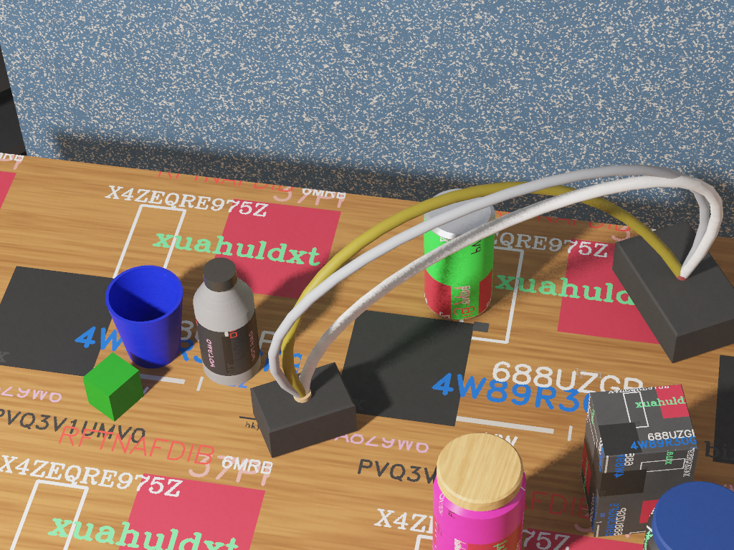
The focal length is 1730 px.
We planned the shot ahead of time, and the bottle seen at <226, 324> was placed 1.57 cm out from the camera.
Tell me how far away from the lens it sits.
That 1.57 cm doesn't fit this picture. I'd estimate 1.57 m.
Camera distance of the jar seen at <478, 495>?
Roughly 1.38 m.
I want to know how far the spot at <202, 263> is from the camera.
Roughly 1.74 m.
